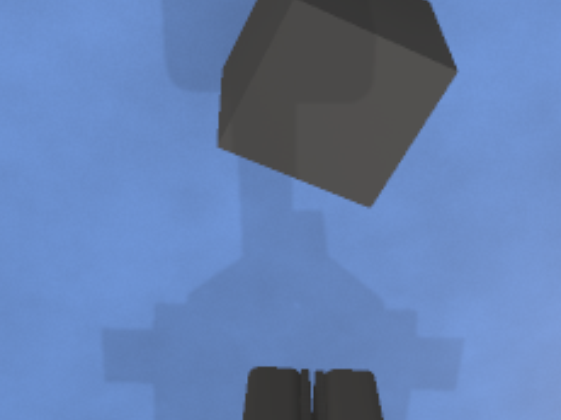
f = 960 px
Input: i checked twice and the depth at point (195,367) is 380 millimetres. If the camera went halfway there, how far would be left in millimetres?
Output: 190 millimetres
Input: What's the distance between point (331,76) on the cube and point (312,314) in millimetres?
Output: 134 millimetres
